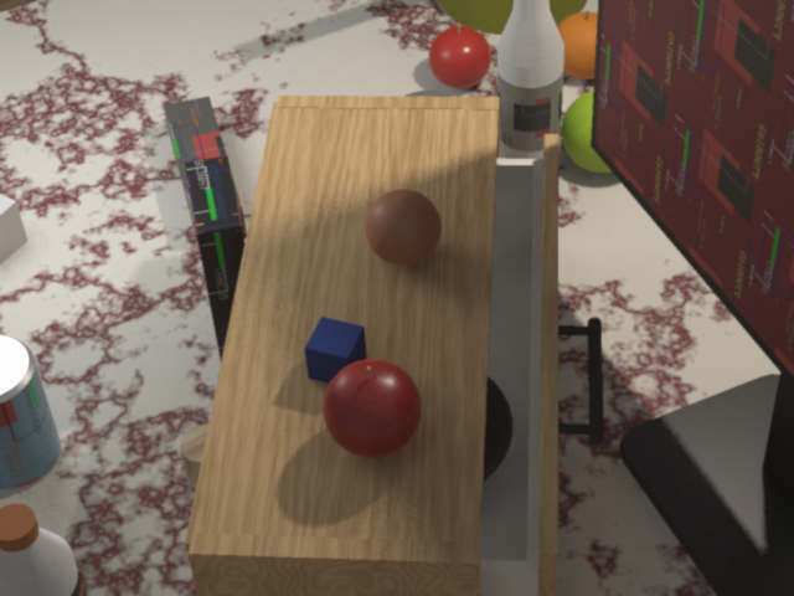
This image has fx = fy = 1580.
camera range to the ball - 44.8 in
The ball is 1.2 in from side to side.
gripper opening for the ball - 1.2 in
